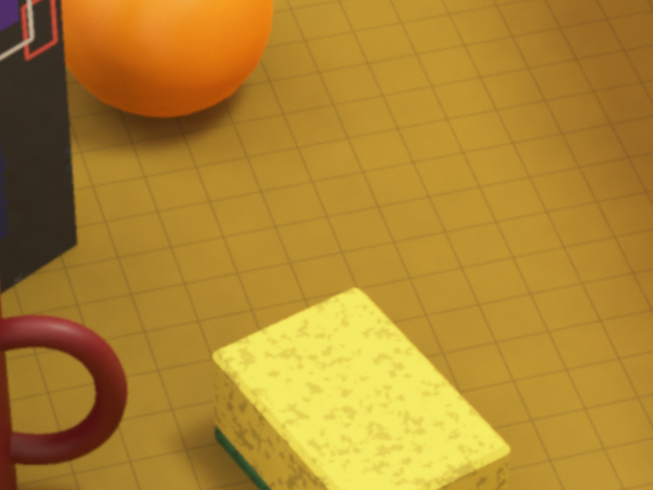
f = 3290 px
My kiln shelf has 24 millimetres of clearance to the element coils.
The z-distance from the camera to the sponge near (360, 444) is 1003 millimetres.
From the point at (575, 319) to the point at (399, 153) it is 100 millimetres.
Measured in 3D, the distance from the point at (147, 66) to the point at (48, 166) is 61 millimetres.
